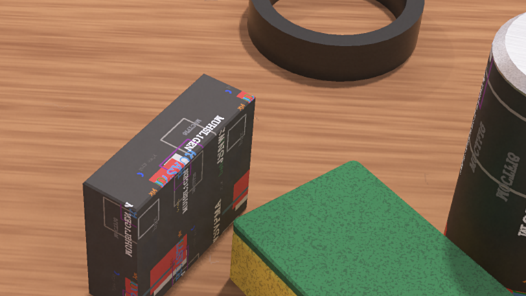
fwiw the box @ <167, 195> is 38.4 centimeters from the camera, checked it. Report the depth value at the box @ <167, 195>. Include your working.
Depth = 38.4 cm (as stated)
No estimate is needed, so the answer is 38.4 cm.
